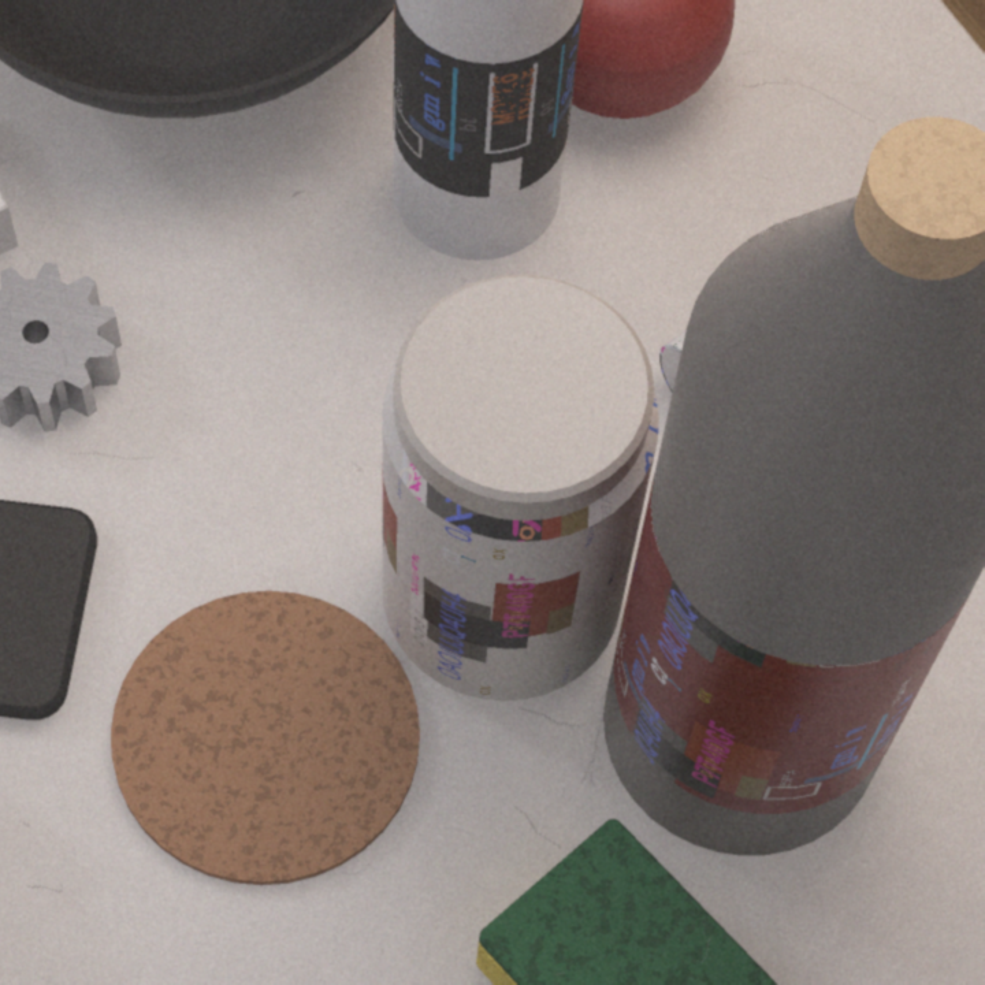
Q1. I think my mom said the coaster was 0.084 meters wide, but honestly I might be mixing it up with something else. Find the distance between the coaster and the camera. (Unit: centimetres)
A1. 77.3 centimetres.

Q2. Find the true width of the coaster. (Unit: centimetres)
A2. 9.8 centimetres.

